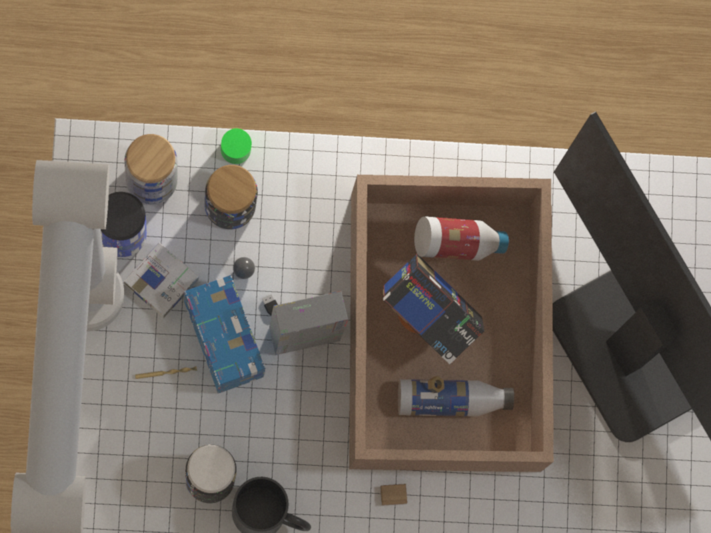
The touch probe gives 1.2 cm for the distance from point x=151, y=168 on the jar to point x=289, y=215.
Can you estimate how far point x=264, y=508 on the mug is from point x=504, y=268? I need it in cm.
47 cm.

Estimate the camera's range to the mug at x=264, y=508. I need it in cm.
341 cm.

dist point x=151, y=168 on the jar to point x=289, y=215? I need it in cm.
That 1.2 cm doesn't fit this picture. I'd estimate 24 cm.

